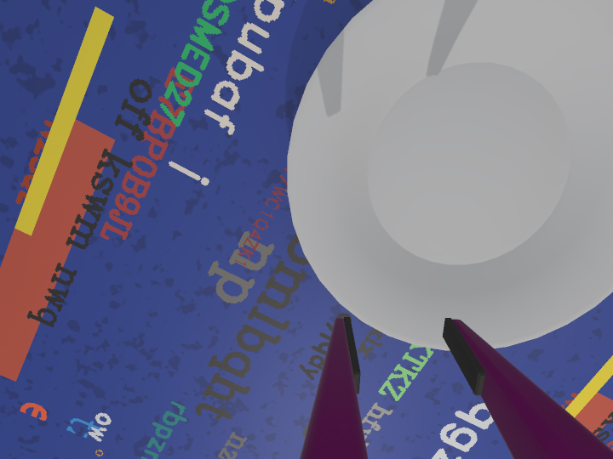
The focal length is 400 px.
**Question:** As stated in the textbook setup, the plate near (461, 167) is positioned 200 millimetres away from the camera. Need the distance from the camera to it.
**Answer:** 200 millimetres

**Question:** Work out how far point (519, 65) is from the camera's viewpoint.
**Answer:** about 186 millimetres

